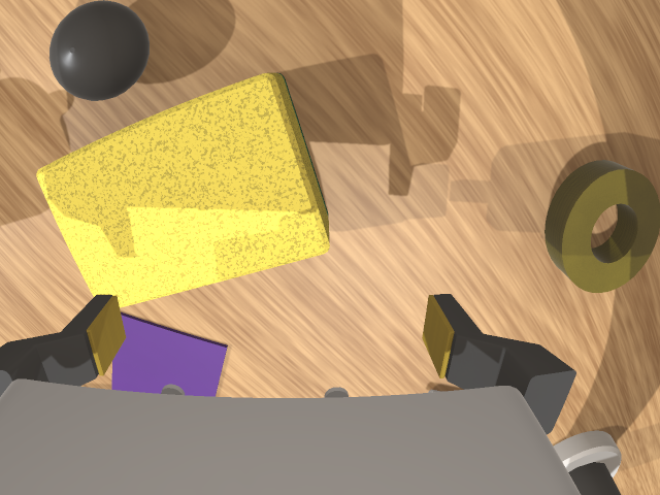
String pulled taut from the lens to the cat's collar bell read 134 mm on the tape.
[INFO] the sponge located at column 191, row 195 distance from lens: 151 mm
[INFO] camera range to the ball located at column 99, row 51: 127 mm
